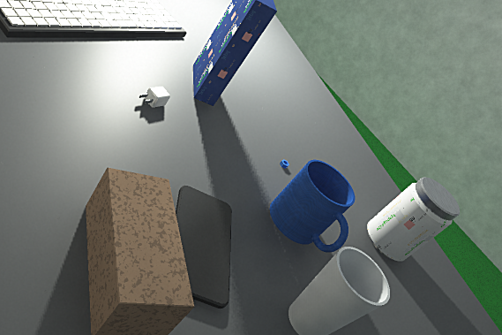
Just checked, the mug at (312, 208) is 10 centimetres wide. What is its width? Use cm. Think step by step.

Actual size ≈ 10.0 cm (your figure)
So the width is 10.0 cm.
